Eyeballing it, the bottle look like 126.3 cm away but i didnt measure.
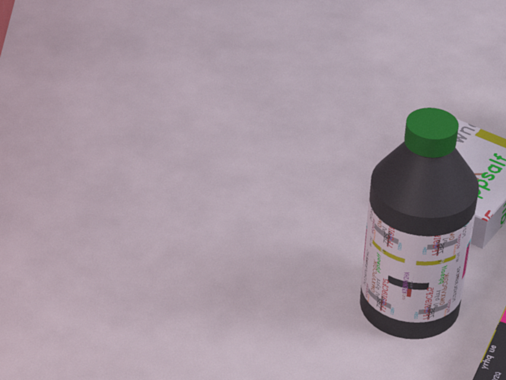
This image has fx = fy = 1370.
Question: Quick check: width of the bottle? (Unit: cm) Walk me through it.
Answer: Depth ~ 80.9 cm
Edge pixels: (367, 215), (472, 231)
Size in the image = sqrt((472 - 367)**2 + (231 - 215)**2) = 106 px
Actual size = depth * size in the image / focal length = 80.9 * 106 / 1370 = 6.3 cm
